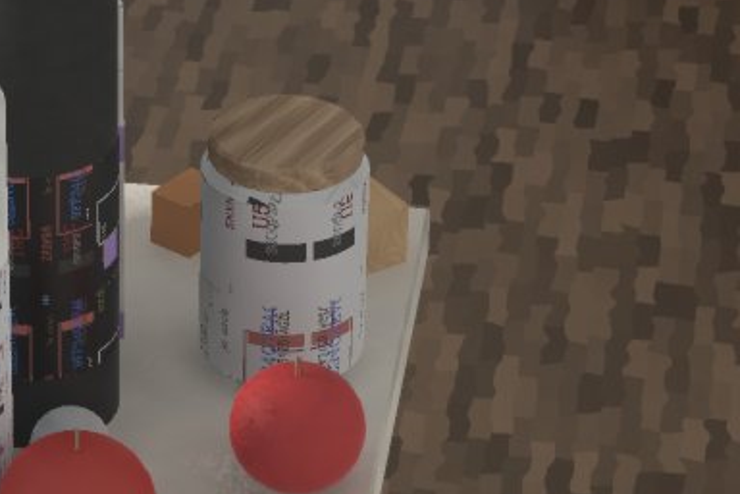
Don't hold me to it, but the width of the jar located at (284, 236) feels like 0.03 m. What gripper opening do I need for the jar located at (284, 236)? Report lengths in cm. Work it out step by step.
Depth ≈ 181.1 cm
Edge pixels: (200, 238), (366, 240)
Apparent size = √((366 − 200)² + (240 − 238)²) = 166 px
Focal length ≈ 3640 px
True size = depth × apparent size / focal length = 181.1 × 166 / 3640 = 8.3 cm
